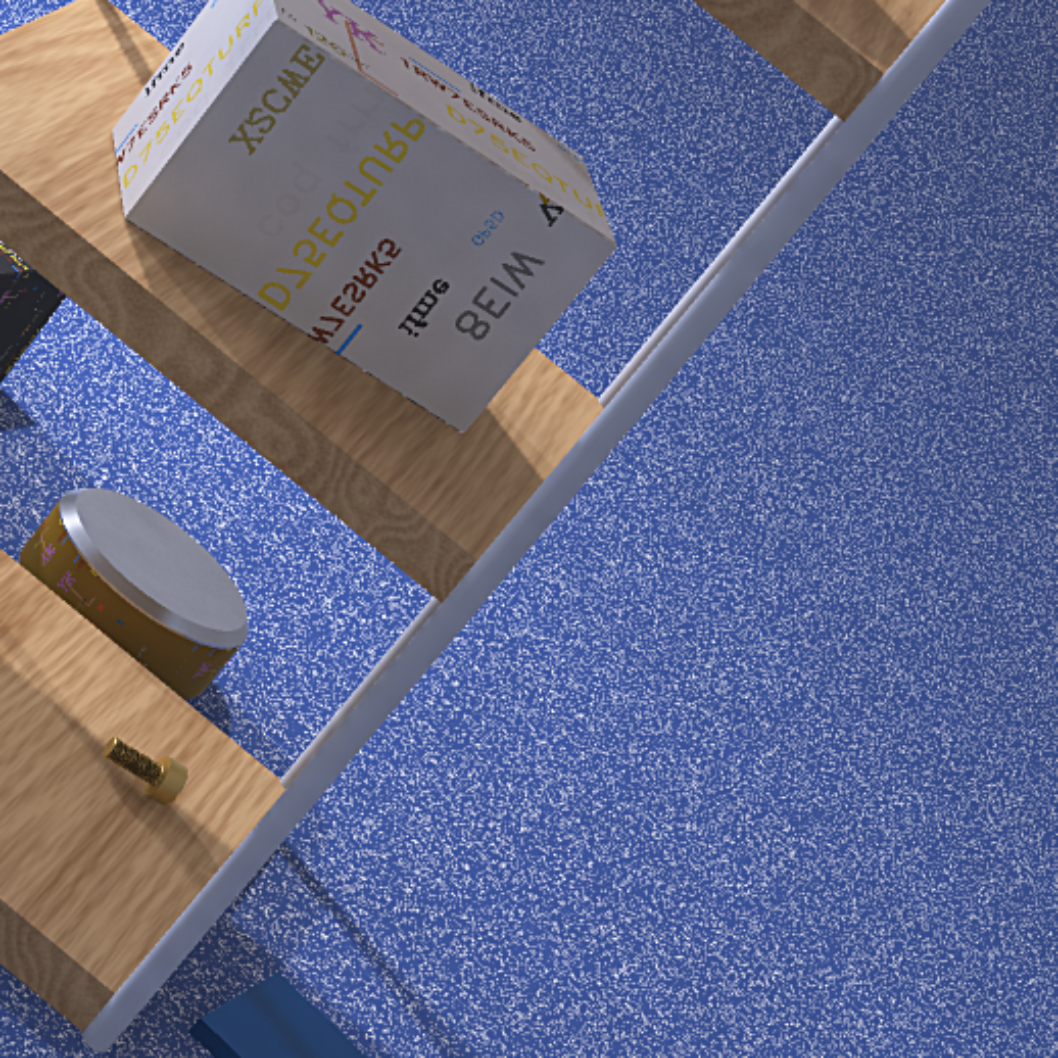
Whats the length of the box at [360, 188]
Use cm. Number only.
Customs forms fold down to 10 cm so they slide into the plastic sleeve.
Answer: 14
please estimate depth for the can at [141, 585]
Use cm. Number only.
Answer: 148
